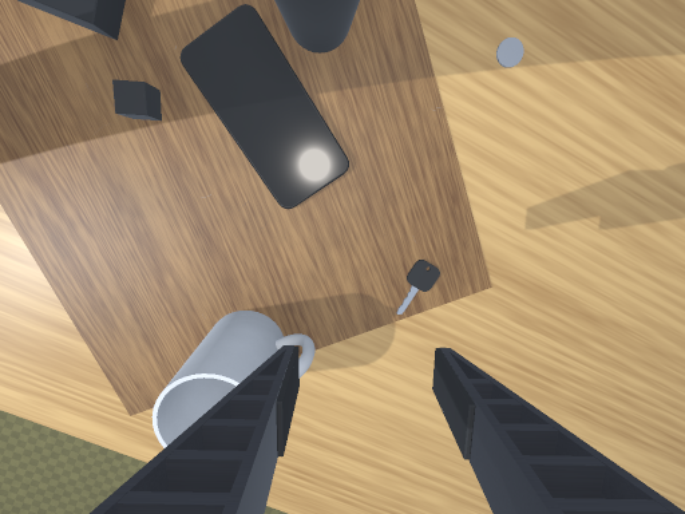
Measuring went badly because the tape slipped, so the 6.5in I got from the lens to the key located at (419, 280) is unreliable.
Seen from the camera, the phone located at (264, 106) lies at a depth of 10.5in.
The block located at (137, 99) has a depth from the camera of 9.7in.
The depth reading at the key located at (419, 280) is 12.2in.
